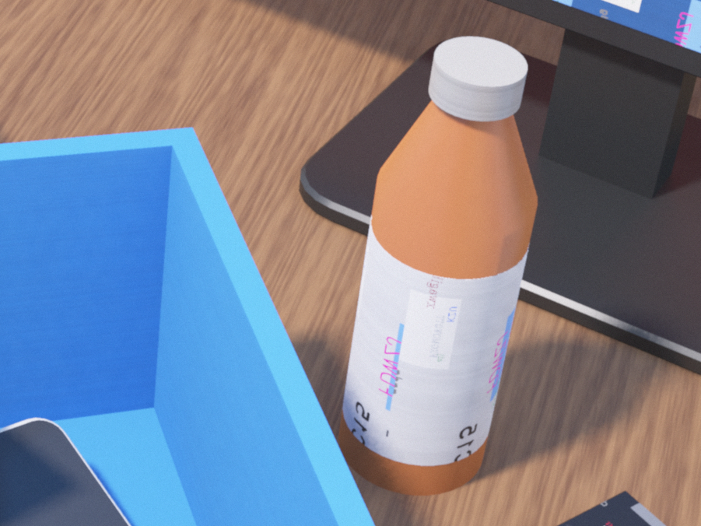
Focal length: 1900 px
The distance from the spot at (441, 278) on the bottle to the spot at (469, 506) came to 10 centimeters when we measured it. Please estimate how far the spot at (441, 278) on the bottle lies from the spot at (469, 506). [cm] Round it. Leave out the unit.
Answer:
10
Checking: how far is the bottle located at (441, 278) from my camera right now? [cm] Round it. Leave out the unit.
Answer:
61
